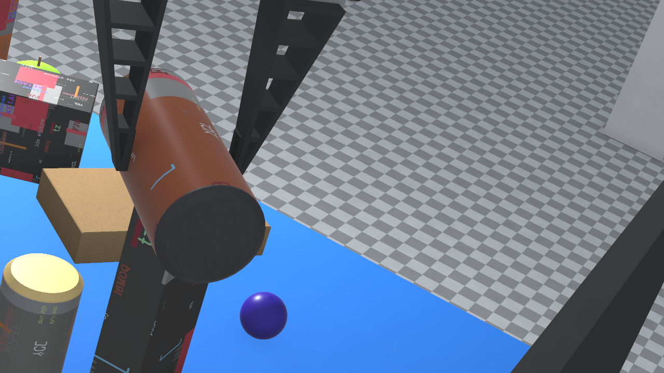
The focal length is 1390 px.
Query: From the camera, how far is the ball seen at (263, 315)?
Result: 113.6 centimetres
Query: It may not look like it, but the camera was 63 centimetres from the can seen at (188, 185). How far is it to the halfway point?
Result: 31.5 centimetres
